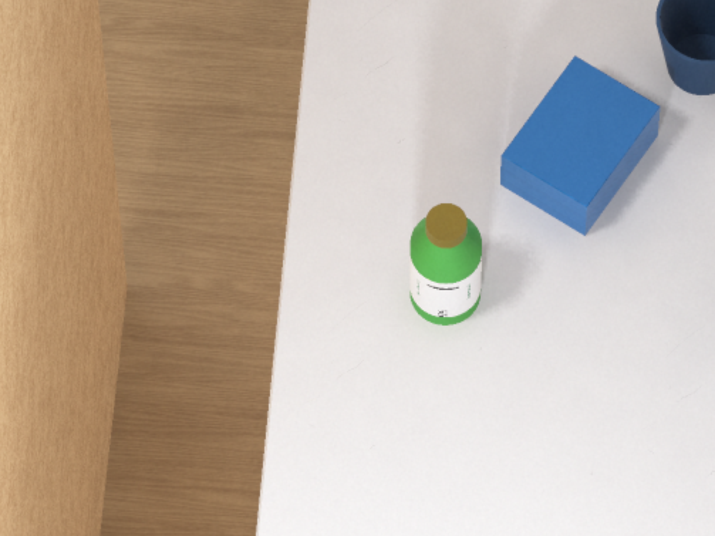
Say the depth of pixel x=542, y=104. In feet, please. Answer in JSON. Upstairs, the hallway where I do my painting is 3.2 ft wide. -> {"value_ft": 14.7}
